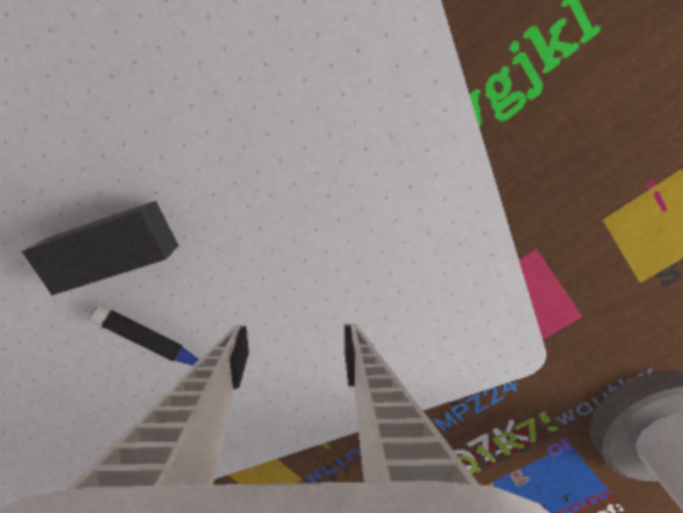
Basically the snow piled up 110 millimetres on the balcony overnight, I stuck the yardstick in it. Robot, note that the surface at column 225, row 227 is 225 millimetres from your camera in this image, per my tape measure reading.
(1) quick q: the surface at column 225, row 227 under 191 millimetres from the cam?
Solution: no
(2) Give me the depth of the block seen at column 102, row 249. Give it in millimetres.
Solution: 207 millimetres
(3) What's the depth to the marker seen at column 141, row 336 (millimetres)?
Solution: 238 millimetres
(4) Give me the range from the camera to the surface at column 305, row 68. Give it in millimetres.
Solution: 198 millimetres
